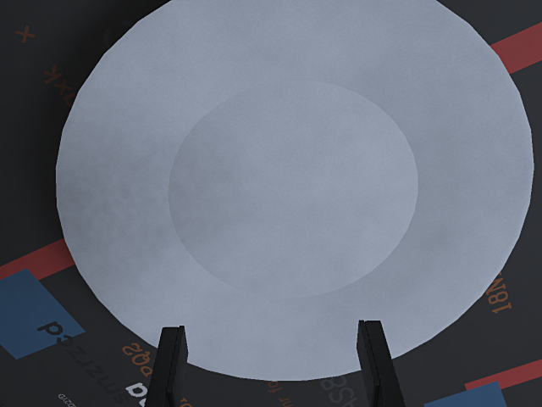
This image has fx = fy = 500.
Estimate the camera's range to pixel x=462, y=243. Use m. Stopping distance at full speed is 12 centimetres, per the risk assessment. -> approx. 0.226 m
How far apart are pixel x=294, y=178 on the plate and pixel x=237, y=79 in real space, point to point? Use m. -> approx. 0.05 m
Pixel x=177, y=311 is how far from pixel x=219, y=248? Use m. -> approx. 0.038 m
